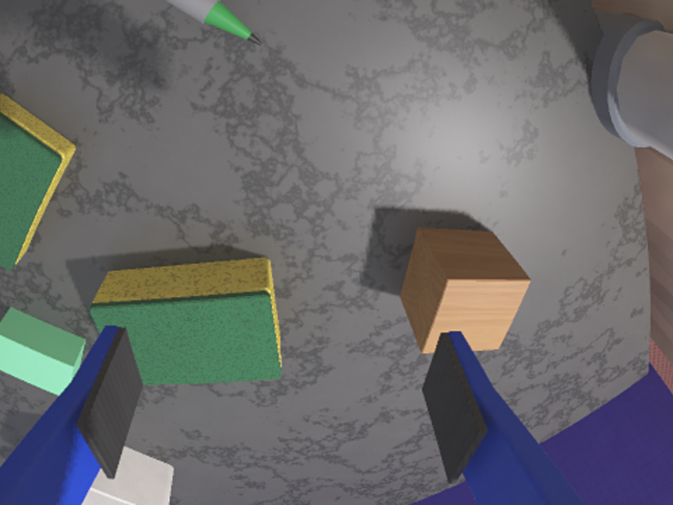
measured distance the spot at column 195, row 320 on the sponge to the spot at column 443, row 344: 0.172 meters
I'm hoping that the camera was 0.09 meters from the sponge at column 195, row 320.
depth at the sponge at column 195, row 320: 0.232 meters
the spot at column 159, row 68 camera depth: 0.19 meters
